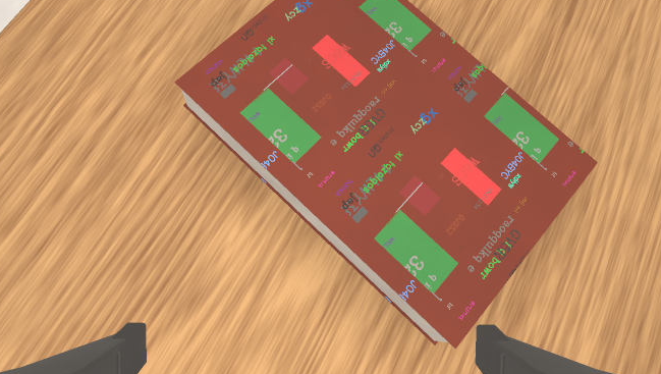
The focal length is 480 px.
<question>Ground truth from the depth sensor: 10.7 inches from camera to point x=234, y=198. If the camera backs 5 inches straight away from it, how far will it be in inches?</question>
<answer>15.7 inches</answer>
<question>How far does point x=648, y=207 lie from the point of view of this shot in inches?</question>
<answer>12 inches</answer>
